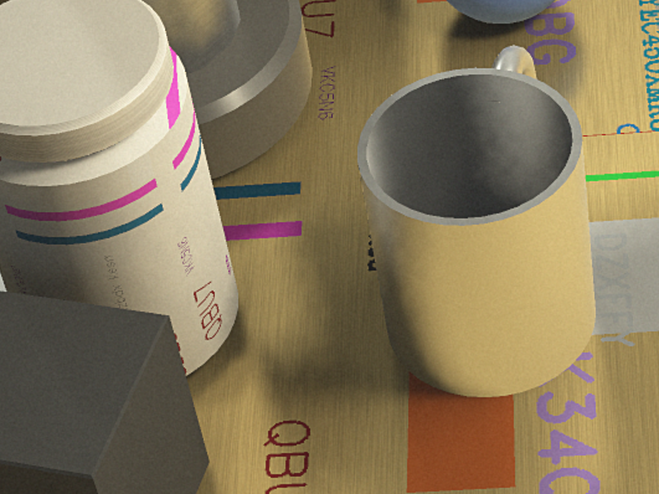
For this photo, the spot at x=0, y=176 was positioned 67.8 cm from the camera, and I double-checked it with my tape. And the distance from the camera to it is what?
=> 67.8 cm
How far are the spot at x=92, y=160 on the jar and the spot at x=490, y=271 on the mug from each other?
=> About 12.5 cm
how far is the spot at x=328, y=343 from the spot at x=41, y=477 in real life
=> About 14.2 cm
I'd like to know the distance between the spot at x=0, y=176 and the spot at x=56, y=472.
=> About 9.5 cm
